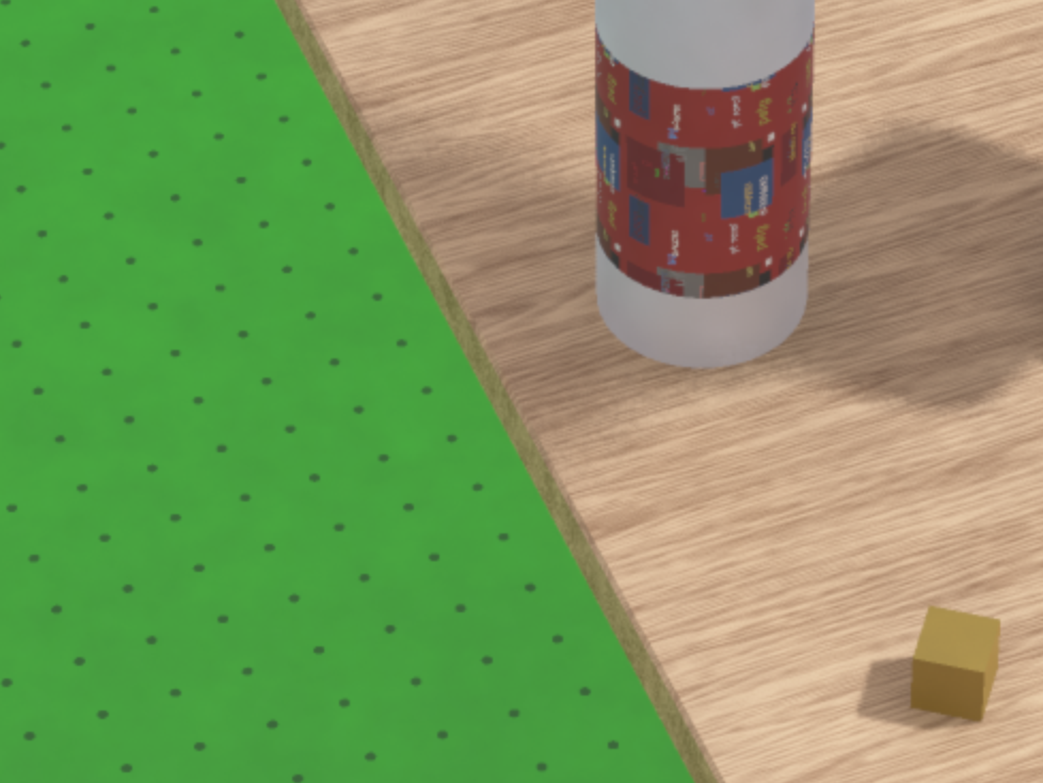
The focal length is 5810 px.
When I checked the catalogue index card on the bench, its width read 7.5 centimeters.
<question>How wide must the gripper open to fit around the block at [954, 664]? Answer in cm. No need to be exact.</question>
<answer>3 centimeters.</answer>
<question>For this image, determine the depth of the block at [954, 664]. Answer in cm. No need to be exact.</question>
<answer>223 centimeters.</answer>
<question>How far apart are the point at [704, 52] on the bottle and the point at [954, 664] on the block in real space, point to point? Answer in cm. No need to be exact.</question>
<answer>26 centimeters.</answer>
